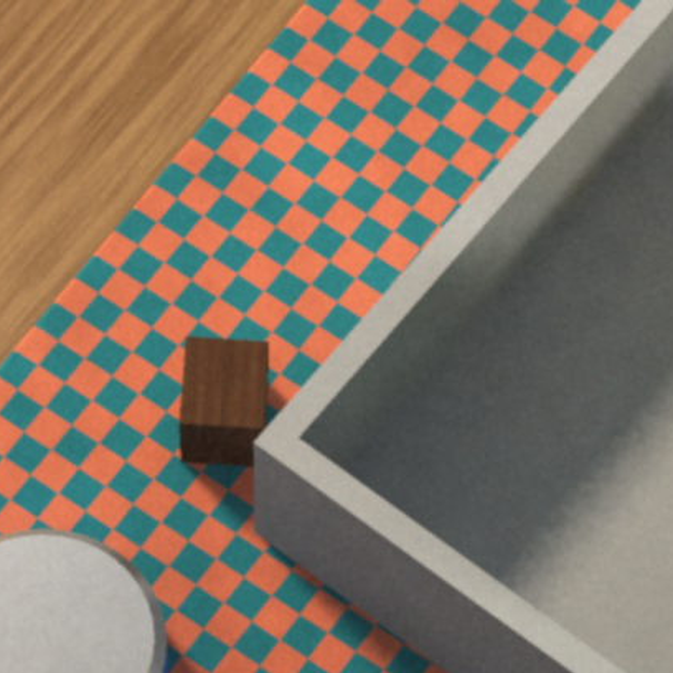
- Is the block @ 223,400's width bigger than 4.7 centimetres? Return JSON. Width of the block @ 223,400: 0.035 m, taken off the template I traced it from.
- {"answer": false}
